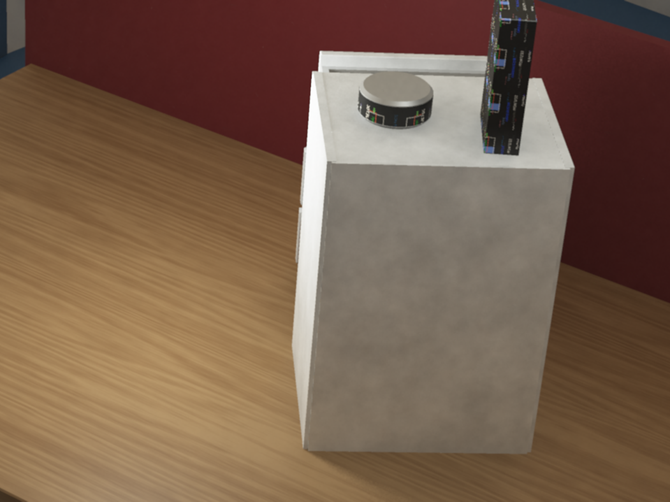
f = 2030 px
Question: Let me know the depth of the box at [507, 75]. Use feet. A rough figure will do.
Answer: 7

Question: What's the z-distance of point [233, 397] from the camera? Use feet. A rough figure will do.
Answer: 8

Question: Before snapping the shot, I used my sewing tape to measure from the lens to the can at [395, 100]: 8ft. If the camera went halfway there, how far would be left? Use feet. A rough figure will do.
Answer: 4

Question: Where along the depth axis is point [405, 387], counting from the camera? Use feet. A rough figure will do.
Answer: 8

